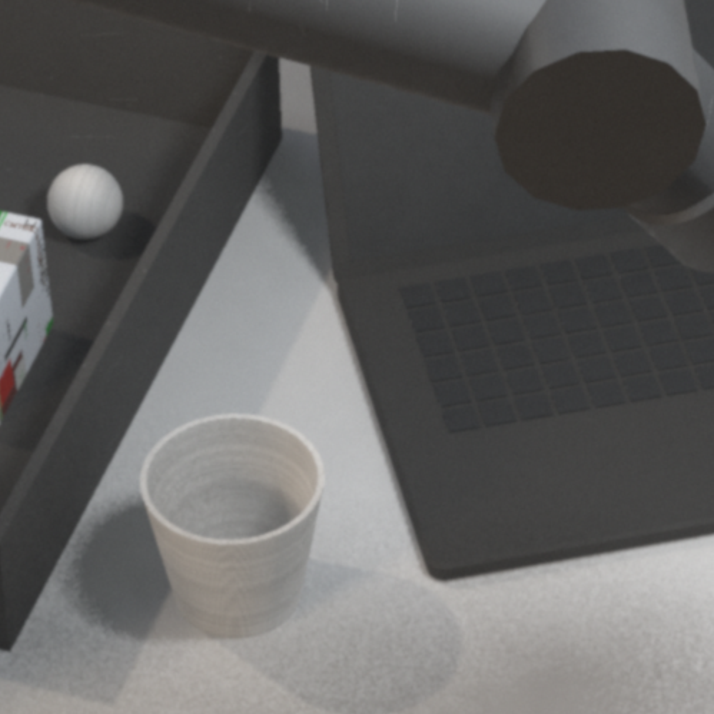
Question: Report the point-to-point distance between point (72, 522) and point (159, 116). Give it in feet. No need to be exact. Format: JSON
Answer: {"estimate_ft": 1}

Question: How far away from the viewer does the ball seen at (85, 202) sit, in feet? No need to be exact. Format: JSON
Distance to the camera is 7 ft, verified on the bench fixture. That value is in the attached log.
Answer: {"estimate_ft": 7}

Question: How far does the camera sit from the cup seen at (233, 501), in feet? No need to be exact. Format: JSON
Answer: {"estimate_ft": 7}

